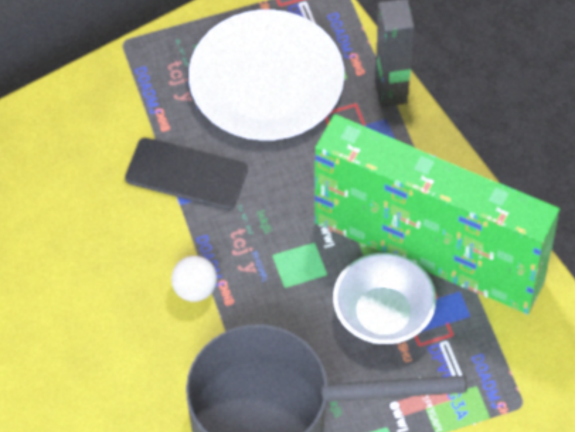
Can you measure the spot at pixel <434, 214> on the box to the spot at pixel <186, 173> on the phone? In the real scene, the spot at pixel <434, 214> on the box and the spot at pixel <186, 173> on the phone are separated by 0.37 metres, point to point.
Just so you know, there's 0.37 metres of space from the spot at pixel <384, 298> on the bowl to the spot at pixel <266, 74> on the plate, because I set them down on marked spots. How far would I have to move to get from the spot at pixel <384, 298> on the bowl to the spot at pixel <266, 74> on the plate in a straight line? A straight line from the spot at pixel <384, 298> on the bowl to the spot at pixel <266, 74> on the plate would be 0.37 metres long.
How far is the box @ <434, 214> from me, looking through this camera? The camera is separated from the box @ <434, 214> by 2.82 metres.
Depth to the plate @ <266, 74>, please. In camera coordinates, the plate @ <266, 74> has a depth of 3.09 metres.
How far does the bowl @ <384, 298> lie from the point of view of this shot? Measured from the camera, the bowl @ <384, 298> is 2.93 metres away.
